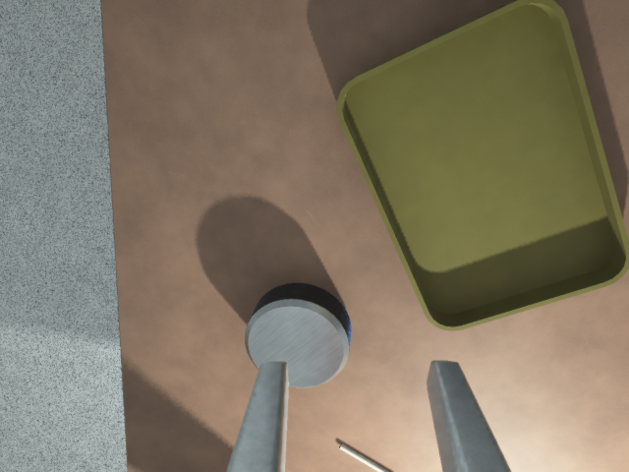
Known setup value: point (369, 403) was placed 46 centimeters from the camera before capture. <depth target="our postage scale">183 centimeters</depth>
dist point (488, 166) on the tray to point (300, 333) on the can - 19 centimeters
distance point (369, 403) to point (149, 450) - 24 centimeters
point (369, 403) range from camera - 46 centimeters
